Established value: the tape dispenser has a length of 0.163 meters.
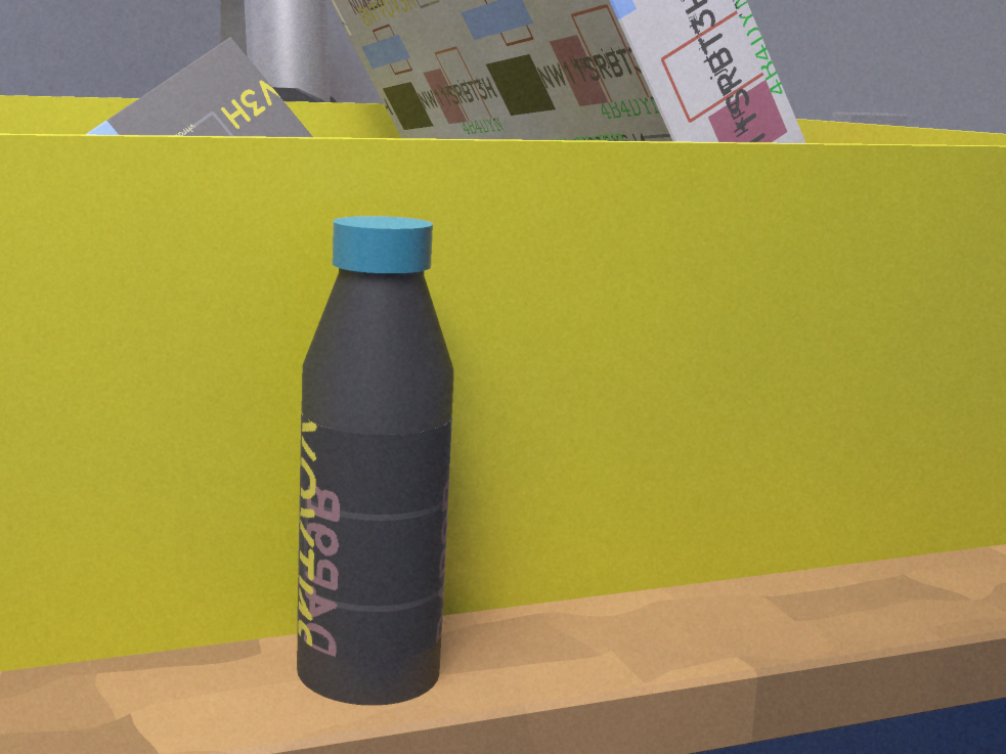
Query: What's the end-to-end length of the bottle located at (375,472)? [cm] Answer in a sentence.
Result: It measures roughly 15cm.
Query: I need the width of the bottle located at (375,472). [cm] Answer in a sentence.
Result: I'd put it at 4.6cm.
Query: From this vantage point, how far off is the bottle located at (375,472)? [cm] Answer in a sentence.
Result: I'd say 35.5cm.
